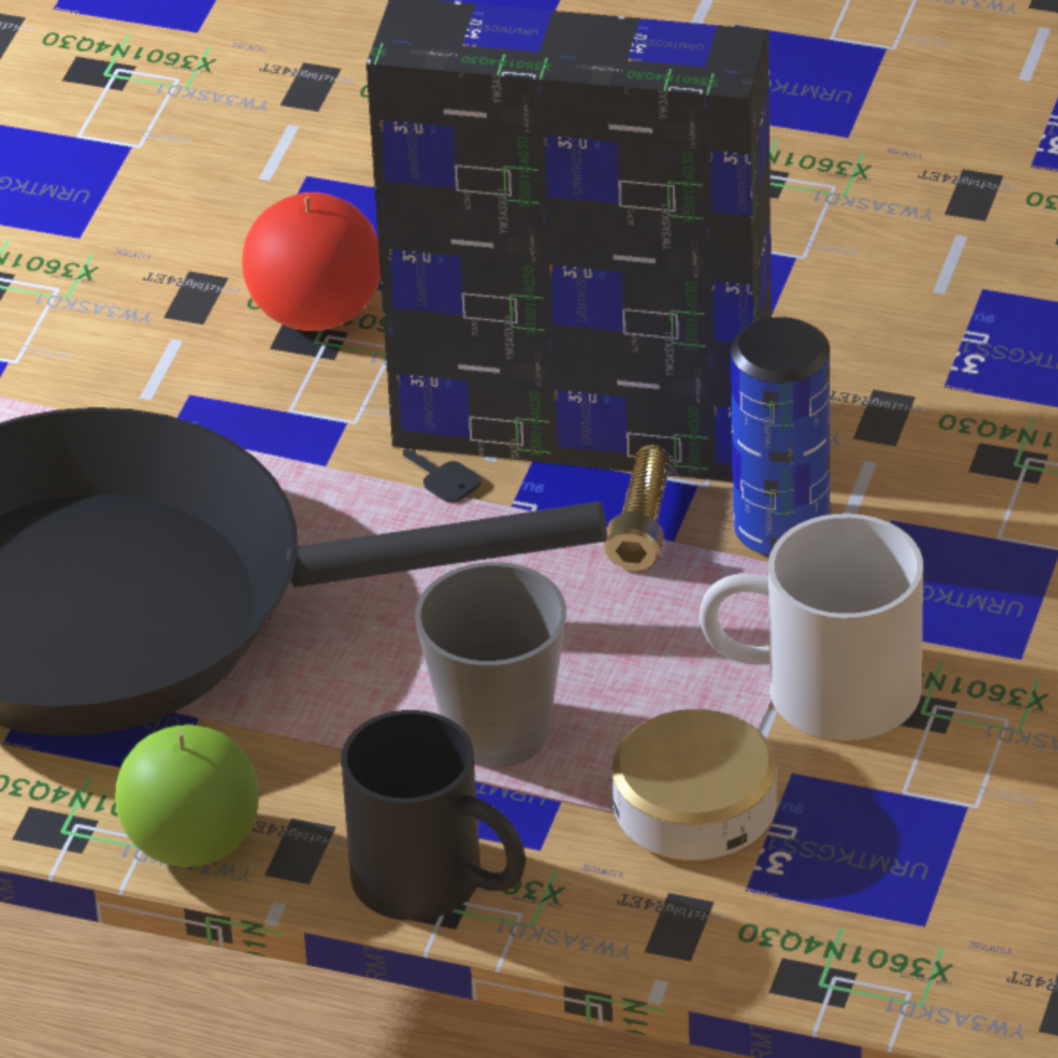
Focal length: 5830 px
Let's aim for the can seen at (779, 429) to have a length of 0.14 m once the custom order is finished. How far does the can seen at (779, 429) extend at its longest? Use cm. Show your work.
Distance from the camera ≈ 314.1 cm
Endpoints: (780, 318), (780, 537)
Span in the image = 537 - 318 = 219 px
Physical span = distance from the camera * span in the image / focal length = 314.1 * 219 / 5830 = 11.8 cm
